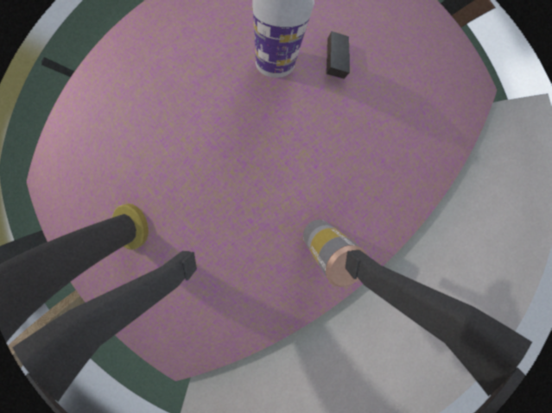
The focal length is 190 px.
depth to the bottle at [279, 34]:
15.6 cm.
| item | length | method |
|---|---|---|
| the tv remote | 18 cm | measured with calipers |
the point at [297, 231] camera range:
31.7 cm.
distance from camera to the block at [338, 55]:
24.5 cm.
